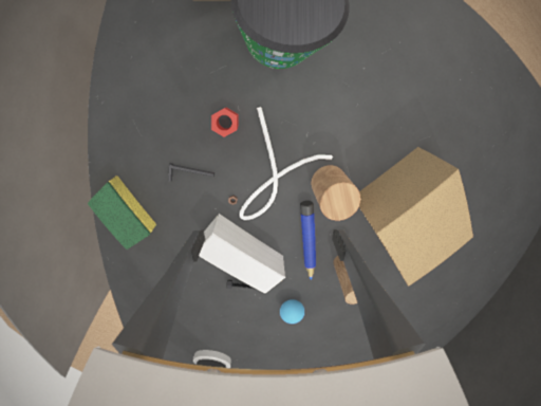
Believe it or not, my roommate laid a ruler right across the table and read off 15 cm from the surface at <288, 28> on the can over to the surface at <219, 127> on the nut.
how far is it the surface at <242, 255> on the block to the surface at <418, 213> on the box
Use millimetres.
199 mm
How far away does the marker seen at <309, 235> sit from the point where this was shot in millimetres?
294 mm
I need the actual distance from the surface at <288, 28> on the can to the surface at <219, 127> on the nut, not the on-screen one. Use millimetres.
150 mm
